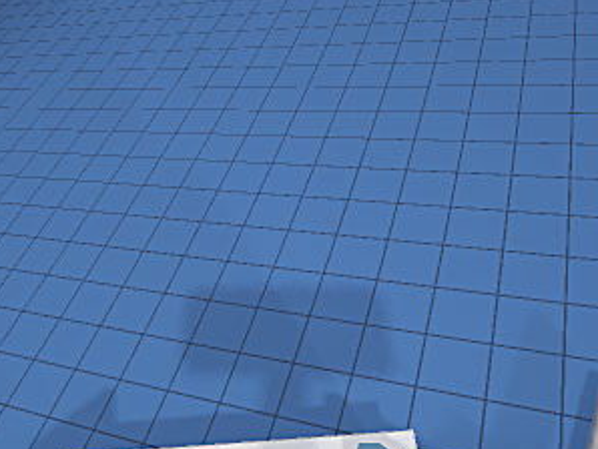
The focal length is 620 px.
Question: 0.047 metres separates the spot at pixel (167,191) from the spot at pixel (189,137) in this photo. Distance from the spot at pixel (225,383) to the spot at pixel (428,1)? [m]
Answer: Approximately 0.299 metres.

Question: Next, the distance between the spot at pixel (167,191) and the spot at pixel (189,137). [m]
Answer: 0.047 metres.

